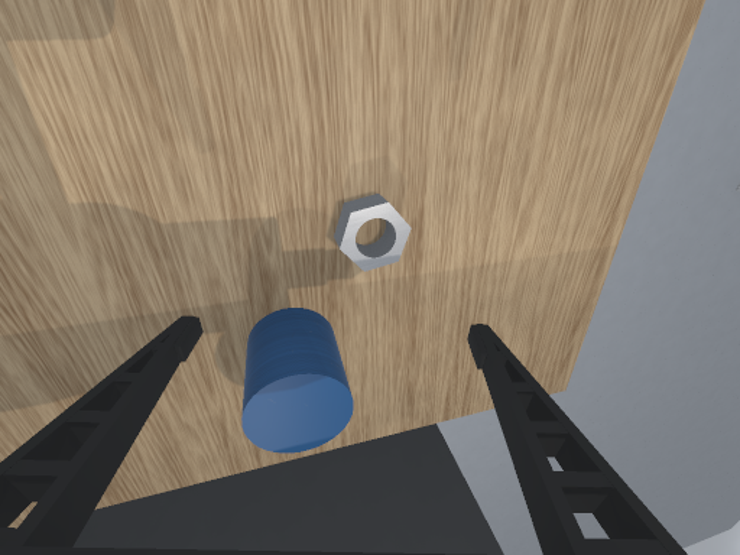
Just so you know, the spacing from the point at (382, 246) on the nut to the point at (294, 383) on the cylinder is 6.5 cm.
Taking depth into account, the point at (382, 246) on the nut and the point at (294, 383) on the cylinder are 6.5 cm apart.
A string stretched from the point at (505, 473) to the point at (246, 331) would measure 181.7 cm.
